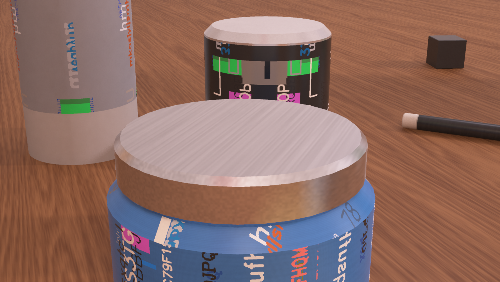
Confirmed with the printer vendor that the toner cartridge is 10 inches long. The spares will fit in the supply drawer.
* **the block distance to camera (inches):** 30
